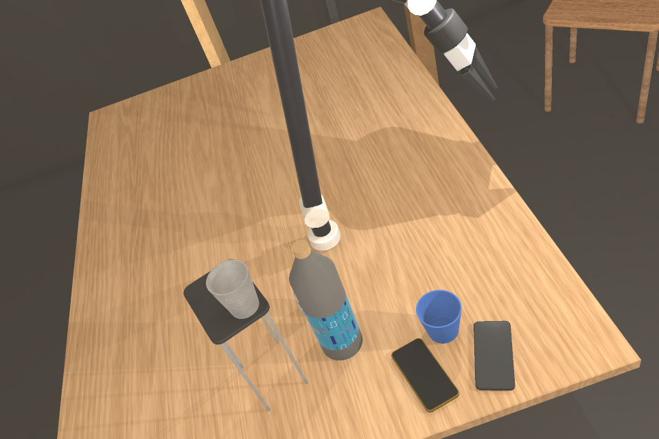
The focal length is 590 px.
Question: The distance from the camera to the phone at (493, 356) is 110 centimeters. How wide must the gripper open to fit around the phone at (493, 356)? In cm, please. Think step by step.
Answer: Depth = 110.0 cm (from the question)
Edges: (474, 356), (512, 355)
Apparent span = √((512 - 474)² + (356 - 355)²) = 38 px
Real span = depth · apparent span / focal length = 110.0 · 38 / 590 = 7.1 cm
